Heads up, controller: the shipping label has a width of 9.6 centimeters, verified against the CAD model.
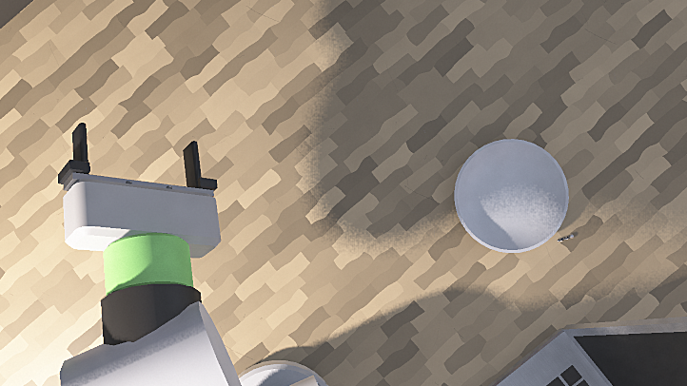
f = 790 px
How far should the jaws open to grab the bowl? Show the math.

Distance from the camera ≈ 80.7 cm
Edges: (460, 170), (562, 221)
Span in pixels = √((562 - 460)² + (221 - 170)²) = 114 px
True span = distance from the camera × span in pixels / focal length = 80.7 × 114 / 790 = 11.6 cm
